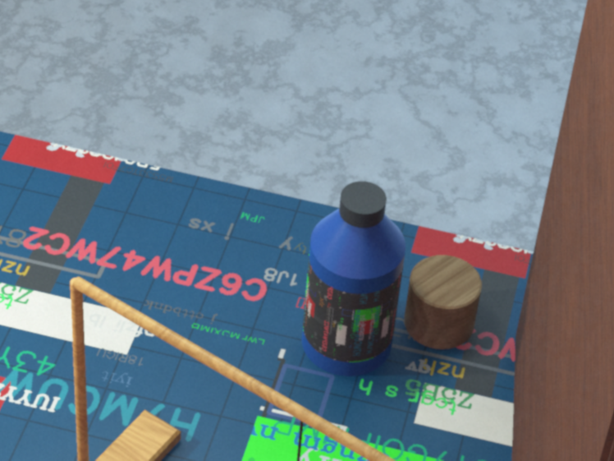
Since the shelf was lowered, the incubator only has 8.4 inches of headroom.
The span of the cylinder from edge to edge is 1.9 inches.
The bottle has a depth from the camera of 46.6 inches.
